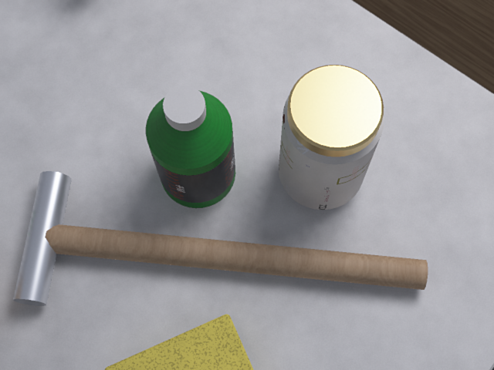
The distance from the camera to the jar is 0.513 meters.
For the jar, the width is 0.071 meters.
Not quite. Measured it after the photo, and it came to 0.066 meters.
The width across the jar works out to 0.066 meters.
